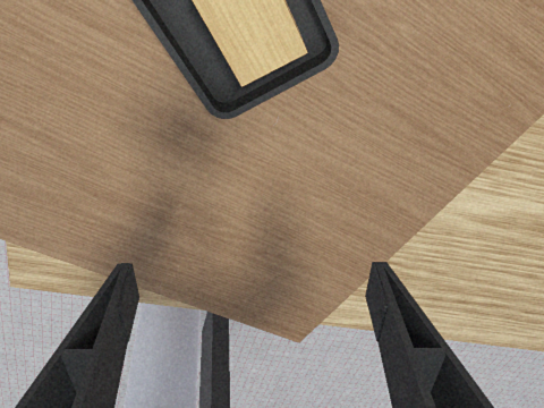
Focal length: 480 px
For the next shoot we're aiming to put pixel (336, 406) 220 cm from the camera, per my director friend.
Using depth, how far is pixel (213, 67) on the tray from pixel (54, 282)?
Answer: 26 cm
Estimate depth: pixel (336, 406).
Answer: 230.3 cm
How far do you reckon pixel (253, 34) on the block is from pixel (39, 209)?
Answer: 23.4 cm
